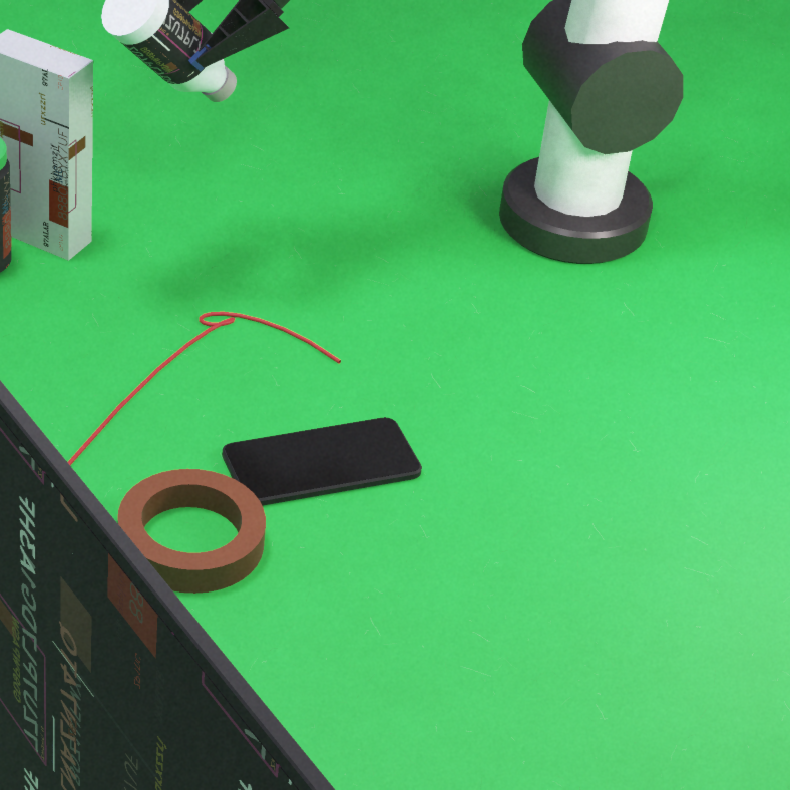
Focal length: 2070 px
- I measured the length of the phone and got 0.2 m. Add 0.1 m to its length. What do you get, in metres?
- 0.3 m
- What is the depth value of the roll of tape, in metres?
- 2.17 m
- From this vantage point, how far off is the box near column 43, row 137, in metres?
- 2.43 m
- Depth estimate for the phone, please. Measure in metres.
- 2.22 m
